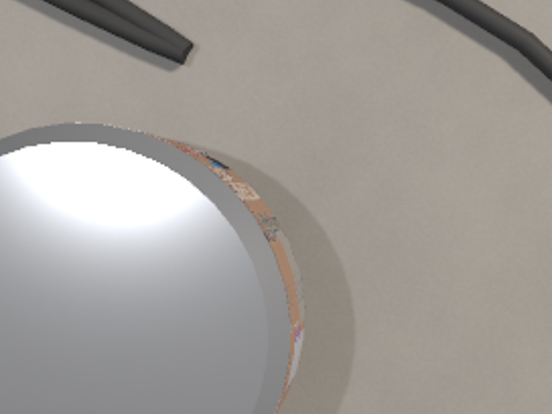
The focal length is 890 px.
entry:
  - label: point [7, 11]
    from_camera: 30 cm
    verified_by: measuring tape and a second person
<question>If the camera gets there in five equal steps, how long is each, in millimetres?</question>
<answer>60 mm</answer>
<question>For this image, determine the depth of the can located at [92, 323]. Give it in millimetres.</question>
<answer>248 mm</answer>
